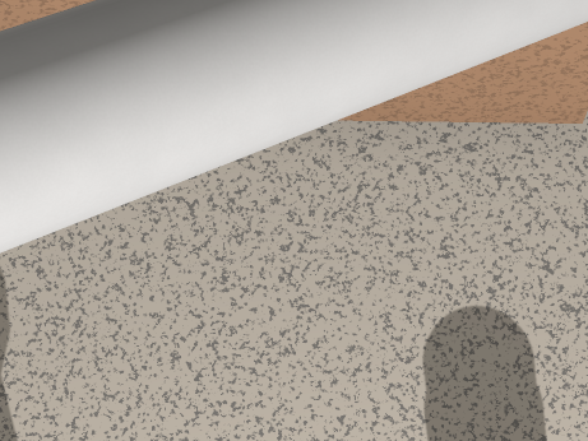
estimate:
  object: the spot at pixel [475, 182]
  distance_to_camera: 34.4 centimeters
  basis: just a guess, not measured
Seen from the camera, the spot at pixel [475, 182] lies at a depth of 106.9 centimeters.
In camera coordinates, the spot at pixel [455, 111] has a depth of 106.7 centimeters.
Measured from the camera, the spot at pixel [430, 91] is 103.7 centimeters away.
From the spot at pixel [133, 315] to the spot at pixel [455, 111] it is 25 centimeters.
